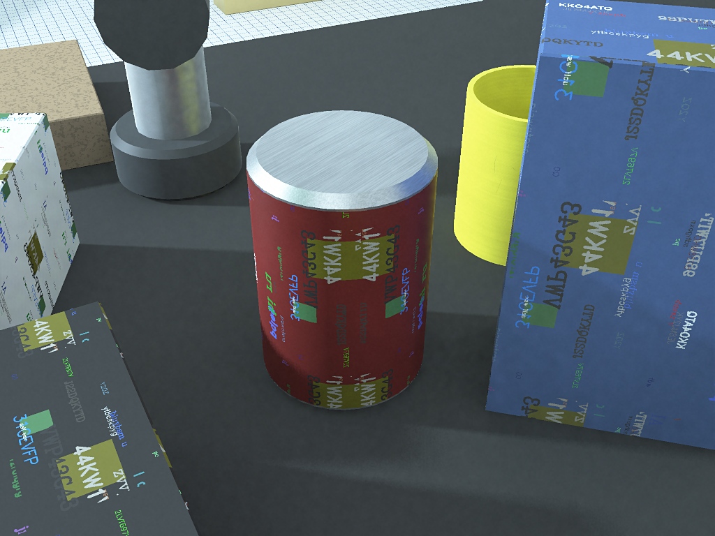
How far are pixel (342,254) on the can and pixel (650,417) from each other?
About 14.6 centimetres.
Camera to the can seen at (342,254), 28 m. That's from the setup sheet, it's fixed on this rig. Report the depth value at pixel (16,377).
About 24.2 centimetres.
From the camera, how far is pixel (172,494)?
About 20.8 centimetres.
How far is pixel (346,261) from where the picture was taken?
About 28.5 centimetres.
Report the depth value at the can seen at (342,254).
Roughly 28.3 centimetres. The 28 m figure must have the wrong number or unit.
